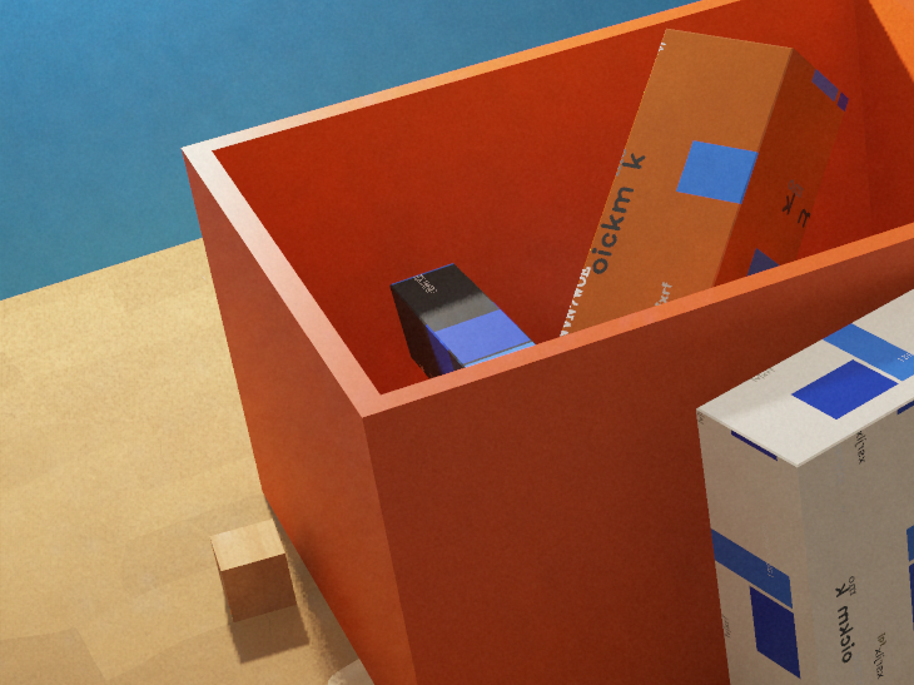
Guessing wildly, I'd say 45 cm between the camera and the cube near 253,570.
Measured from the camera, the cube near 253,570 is 138 cm away.
